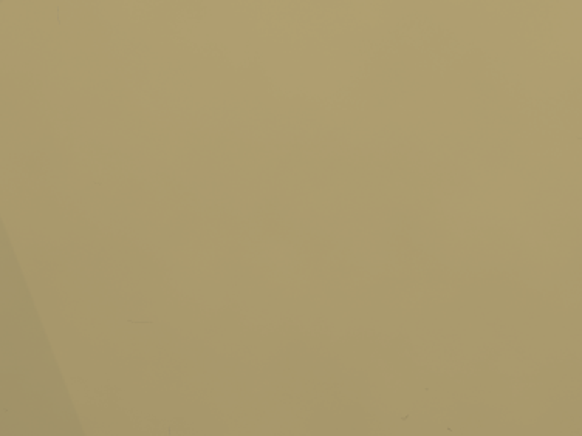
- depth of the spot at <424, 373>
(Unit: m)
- 0.414 m
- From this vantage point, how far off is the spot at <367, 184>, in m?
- 0.388 m
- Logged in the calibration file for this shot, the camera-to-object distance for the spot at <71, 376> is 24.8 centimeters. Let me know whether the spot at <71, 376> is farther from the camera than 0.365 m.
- No
